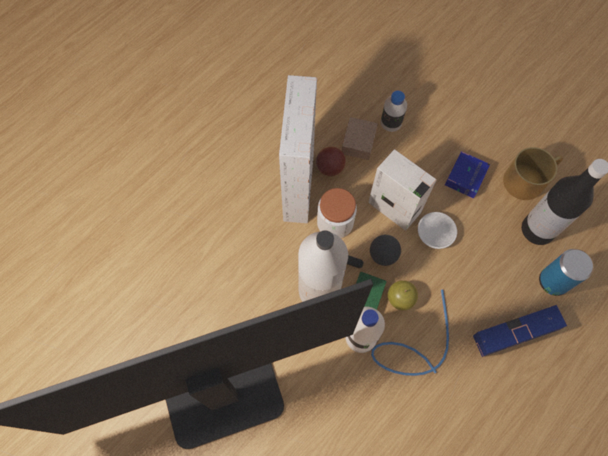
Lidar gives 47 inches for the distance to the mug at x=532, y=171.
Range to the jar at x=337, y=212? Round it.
Depth: 42 inches.
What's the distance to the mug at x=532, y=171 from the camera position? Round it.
47 inches.
